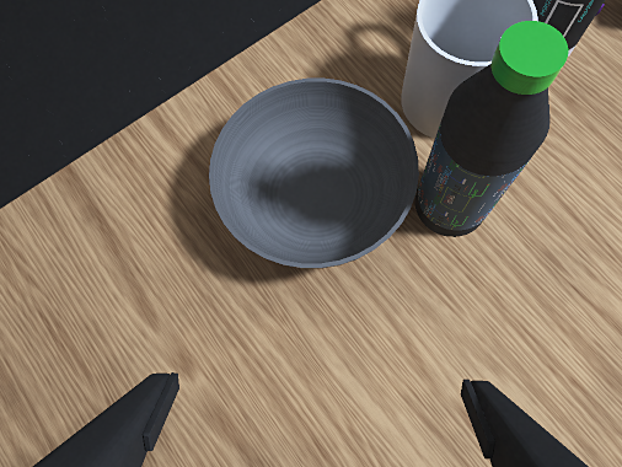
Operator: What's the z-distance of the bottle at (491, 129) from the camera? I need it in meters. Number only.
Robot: 0.249
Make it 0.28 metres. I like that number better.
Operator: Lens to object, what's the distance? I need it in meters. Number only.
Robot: 0.249
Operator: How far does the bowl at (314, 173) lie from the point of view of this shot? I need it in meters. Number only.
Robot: 0.396
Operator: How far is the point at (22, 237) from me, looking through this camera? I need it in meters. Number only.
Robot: 0.397
